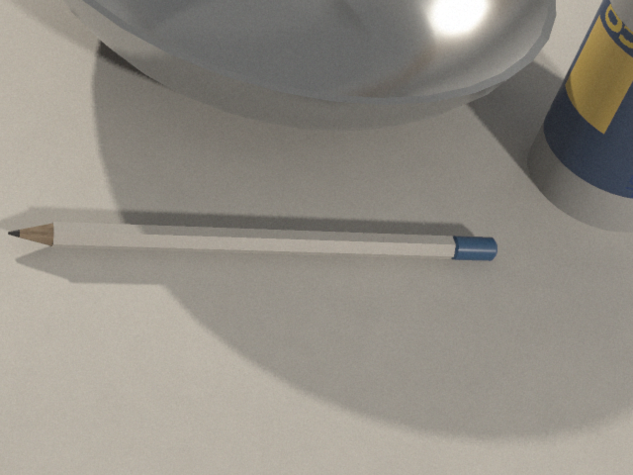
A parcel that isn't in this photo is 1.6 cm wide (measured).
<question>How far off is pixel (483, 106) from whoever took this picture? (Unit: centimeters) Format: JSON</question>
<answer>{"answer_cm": 44.6}</answer>
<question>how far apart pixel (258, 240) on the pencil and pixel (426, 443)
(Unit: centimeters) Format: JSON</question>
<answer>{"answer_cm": 7.5}</answer>
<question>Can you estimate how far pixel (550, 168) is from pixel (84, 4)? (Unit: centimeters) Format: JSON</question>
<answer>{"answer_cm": 15.9}</answer>
